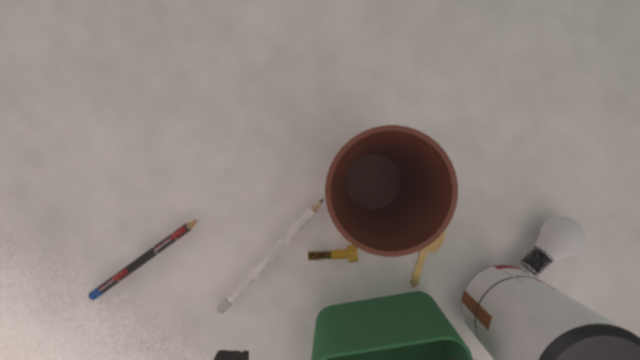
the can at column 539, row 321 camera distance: 21.8cm
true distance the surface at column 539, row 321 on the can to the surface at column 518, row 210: 11.6cm
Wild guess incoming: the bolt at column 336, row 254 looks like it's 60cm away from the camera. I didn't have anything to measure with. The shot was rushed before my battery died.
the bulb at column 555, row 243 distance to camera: 28.7cm
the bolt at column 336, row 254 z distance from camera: 31cm
